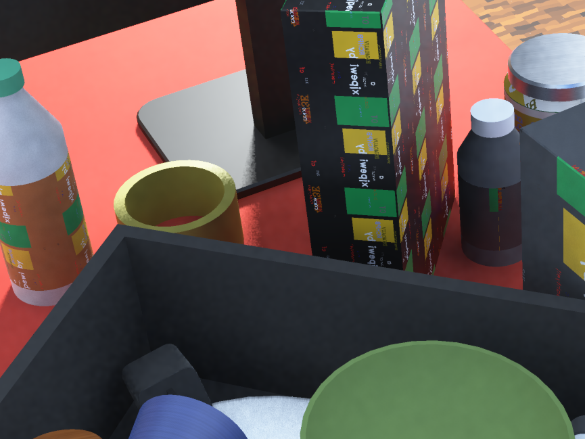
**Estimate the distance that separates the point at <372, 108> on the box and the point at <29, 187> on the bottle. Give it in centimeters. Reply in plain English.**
About 27.7 centimeters, straight-line.

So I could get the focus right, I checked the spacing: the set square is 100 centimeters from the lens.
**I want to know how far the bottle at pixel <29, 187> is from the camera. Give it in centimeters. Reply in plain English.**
The bottle at pixel <29, 187> sits about 102.3 centimeters away.

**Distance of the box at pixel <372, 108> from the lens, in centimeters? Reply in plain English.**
I'd say 87.9 centimeters.

